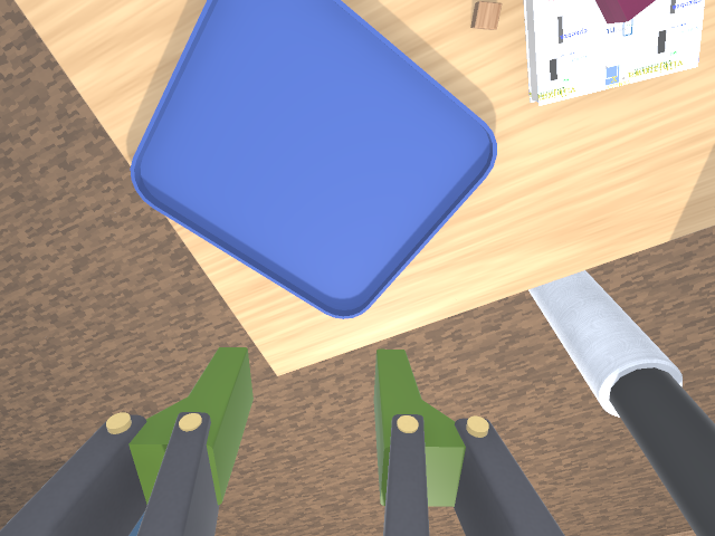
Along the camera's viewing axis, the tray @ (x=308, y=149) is 38.4 cm out.
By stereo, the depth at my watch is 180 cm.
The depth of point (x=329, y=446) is 159.3 cm.
